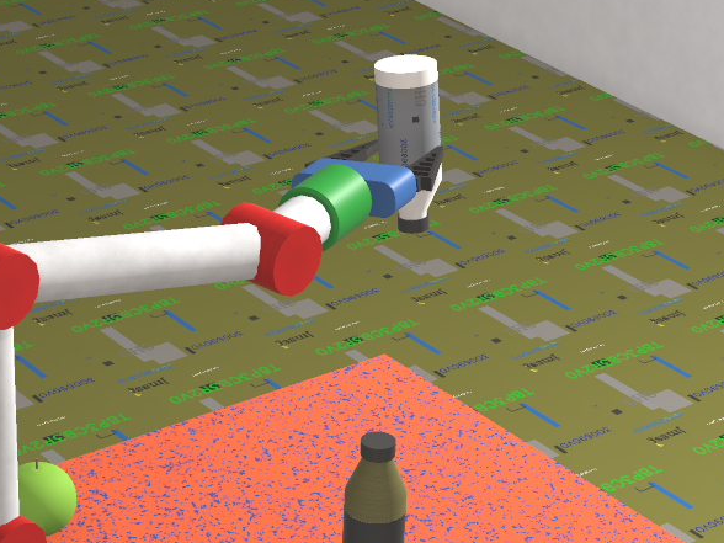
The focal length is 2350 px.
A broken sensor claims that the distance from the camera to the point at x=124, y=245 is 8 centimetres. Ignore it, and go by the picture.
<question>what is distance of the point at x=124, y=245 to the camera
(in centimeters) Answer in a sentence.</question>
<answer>The camera is separated from the point at x=124, y=245 by 188 centimetres.</answer>
